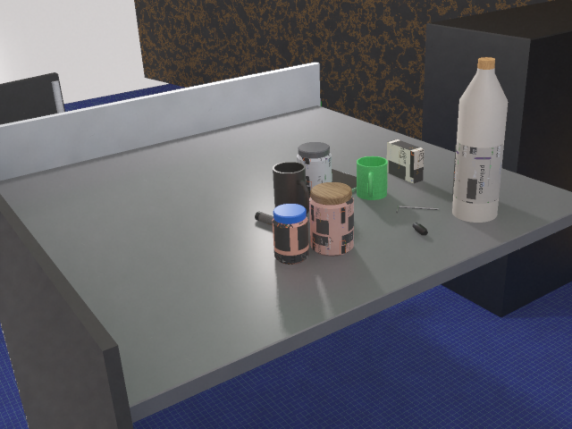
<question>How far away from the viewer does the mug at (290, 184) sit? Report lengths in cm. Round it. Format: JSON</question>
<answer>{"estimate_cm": 132}</answer>
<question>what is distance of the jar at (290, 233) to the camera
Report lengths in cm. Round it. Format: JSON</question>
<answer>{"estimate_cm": 117}</answer>
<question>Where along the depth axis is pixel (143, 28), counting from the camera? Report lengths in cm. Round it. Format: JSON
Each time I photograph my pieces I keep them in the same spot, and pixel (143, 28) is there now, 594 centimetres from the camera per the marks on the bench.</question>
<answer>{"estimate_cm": 594}</answer>
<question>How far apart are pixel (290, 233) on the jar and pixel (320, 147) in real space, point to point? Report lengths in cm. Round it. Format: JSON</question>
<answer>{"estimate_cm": 32}</answer>
